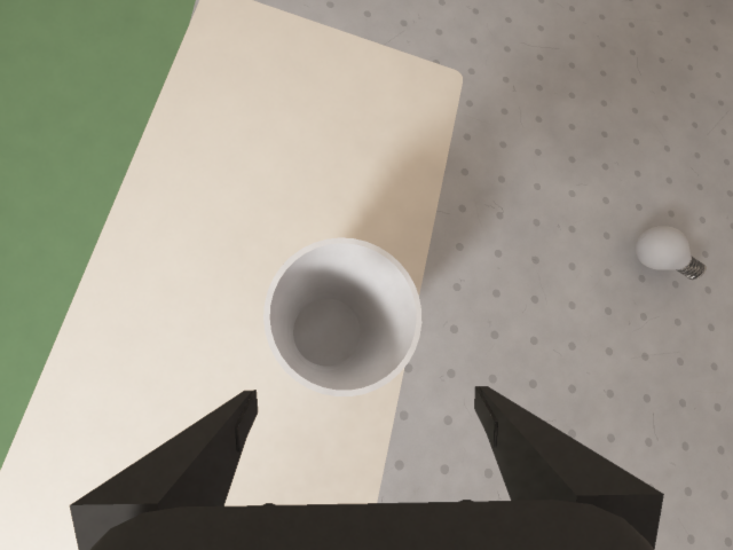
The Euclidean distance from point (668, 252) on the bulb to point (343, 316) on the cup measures 0.277 meters.
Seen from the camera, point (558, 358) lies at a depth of 0.347 meters.
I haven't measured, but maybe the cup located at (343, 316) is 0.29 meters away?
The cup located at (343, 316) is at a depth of 0.318 meters.
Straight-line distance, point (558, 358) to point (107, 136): 1.35 meters.
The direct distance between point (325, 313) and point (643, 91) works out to 0.399 meters.
